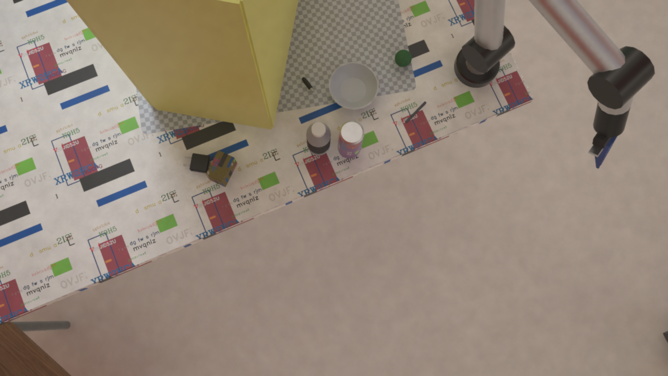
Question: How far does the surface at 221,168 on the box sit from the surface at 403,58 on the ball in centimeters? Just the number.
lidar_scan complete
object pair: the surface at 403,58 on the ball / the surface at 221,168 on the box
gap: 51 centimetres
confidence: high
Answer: 51

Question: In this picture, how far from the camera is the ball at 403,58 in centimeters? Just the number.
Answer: 163

